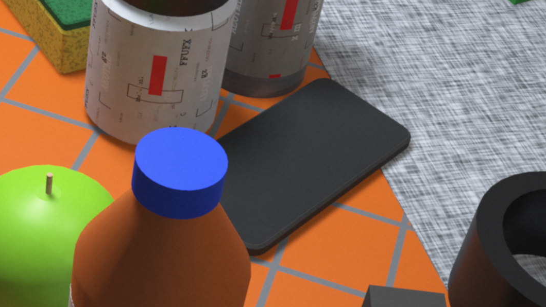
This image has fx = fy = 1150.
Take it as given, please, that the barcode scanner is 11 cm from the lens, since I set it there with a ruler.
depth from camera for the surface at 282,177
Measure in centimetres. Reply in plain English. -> Roughly 59.8 centimetres.
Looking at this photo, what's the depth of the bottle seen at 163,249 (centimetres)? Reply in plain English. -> Roughly 37.2 centimetres from the viewpoint.
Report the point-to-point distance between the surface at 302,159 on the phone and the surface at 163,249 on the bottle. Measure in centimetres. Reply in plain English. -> It comes to 24.7 centimetres.
